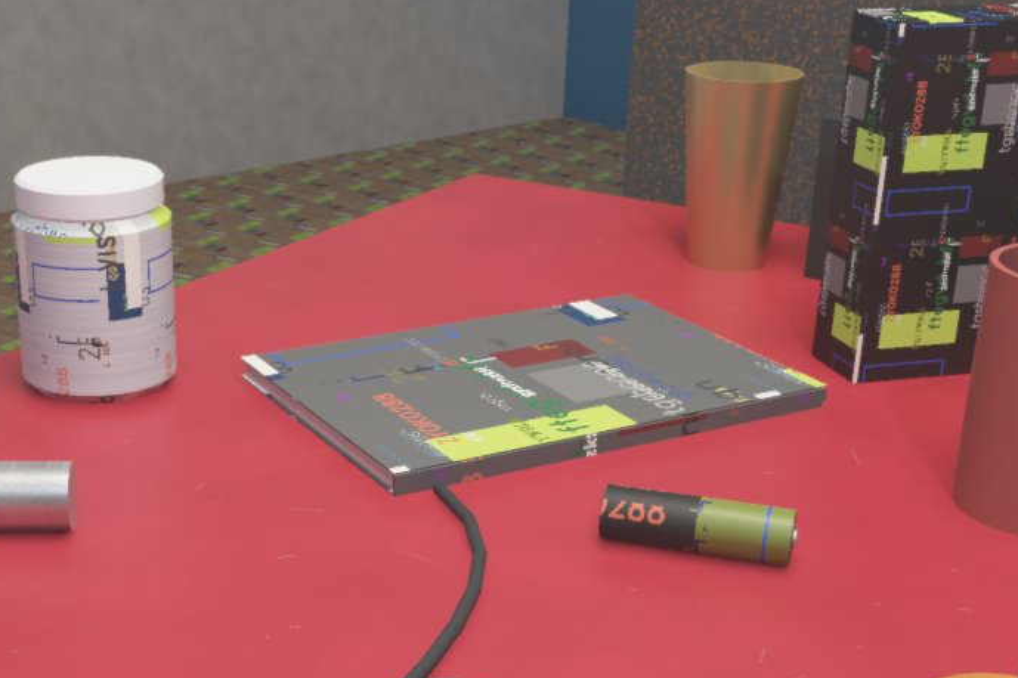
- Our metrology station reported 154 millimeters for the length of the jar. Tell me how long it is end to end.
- It's 154 millimeters long.
